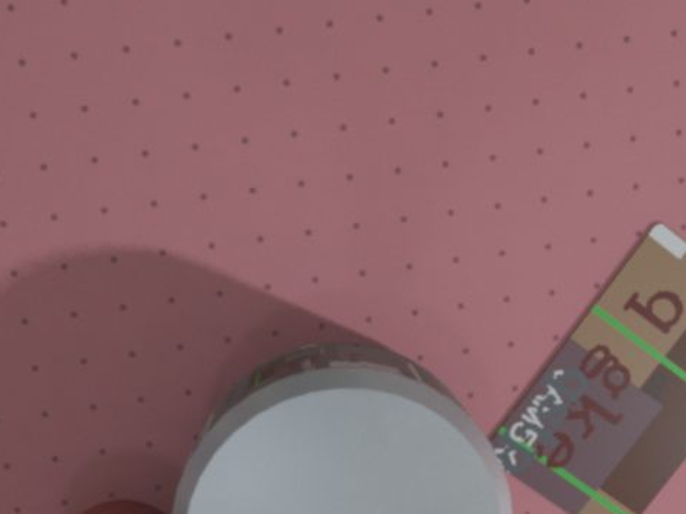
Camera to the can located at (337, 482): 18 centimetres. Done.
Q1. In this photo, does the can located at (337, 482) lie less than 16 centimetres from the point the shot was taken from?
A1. no

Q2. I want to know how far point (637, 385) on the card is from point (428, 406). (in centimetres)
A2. roughly 9.8 centimetres

